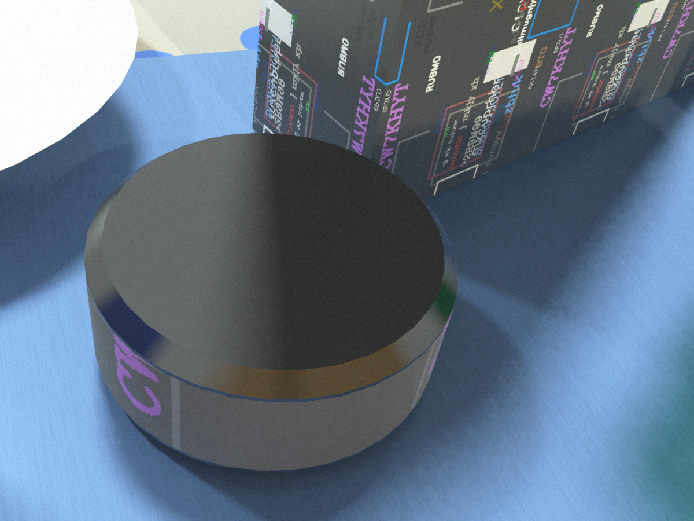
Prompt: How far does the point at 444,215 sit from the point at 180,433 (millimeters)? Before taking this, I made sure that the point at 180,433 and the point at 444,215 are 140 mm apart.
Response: 140

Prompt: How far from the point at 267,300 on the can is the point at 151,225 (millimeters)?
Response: 40

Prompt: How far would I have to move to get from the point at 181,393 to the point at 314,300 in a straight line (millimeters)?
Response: 40

